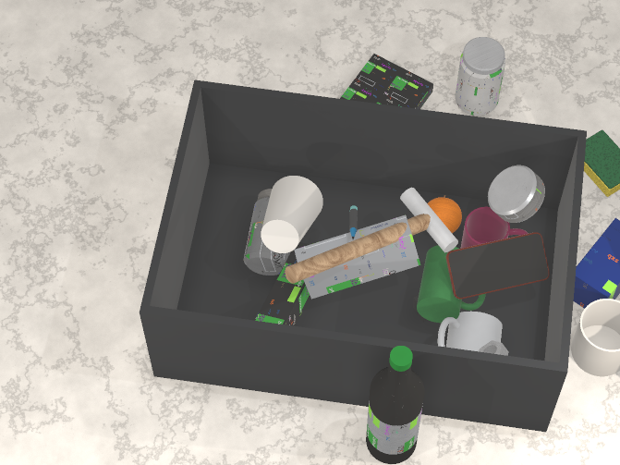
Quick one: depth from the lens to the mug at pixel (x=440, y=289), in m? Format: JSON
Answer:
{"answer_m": 2.24}
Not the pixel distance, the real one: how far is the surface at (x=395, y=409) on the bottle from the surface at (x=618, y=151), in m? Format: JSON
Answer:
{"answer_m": 0.67}
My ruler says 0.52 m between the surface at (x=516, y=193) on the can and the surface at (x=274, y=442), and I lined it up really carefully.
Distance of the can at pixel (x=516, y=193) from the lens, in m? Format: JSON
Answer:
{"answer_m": 2.26}
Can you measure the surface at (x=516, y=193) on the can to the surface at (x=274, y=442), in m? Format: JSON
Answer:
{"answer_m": 0.52}
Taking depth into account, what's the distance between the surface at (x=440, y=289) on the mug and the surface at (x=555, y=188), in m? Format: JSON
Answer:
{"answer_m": 0.29}
